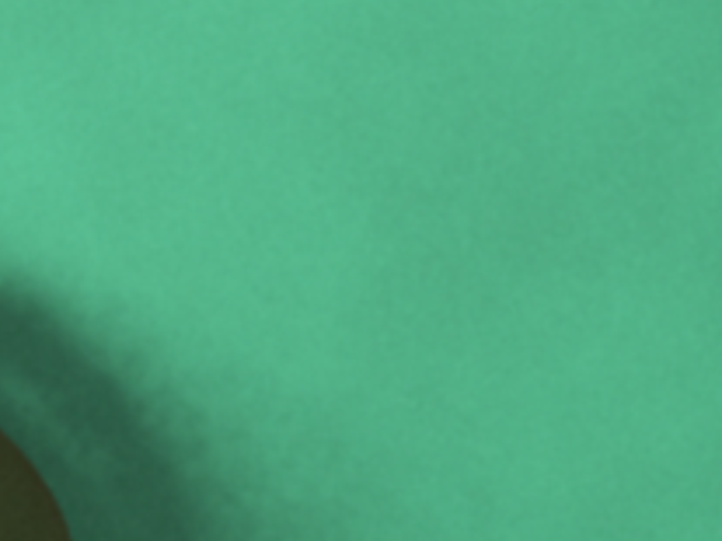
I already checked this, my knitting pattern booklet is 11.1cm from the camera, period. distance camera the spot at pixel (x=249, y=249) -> about 20.7cm
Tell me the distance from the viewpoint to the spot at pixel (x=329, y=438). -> about 21.5cm
